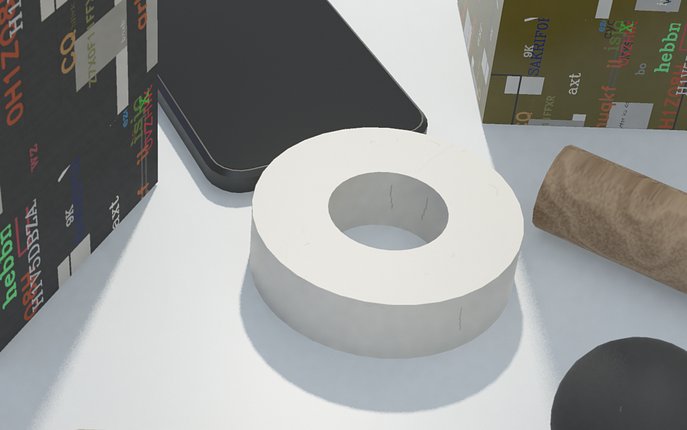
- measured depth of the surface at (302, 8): 47.3 cm
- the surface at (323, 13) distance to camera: 47.2 cm
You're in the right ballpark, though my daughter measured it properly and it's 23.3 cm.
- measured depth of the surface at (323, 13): 23.3 cm
